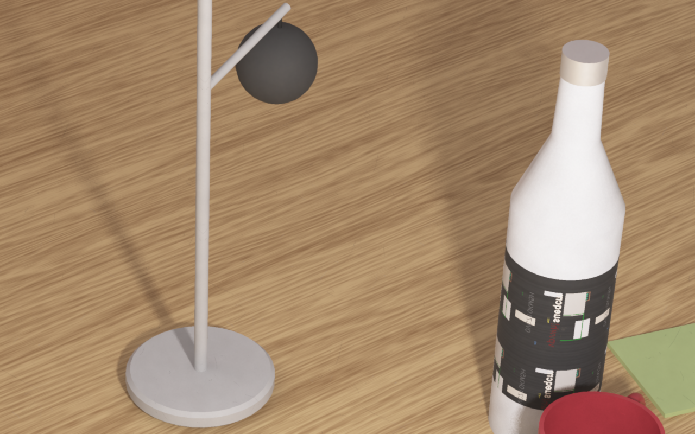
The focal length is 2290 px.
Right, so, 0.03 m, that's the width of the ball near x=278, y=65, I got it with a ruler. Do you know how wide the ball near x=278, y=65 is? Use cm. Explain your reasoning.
True size = 3.0 cm (from the question)
No estimate is needed, so the answer is 3.0 cm.
